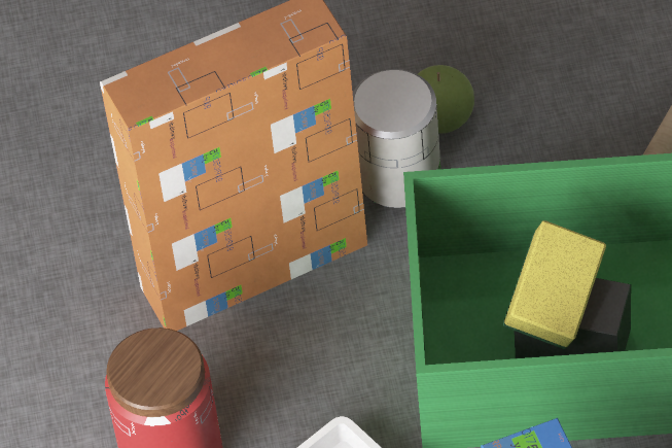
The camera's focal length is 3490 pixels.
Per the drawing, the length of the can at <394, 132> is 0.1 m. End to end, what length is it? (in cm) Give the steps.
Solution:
Real span = 10.0 cm (from the question)
No estimate is needed, so the answer is 10.0 cm.
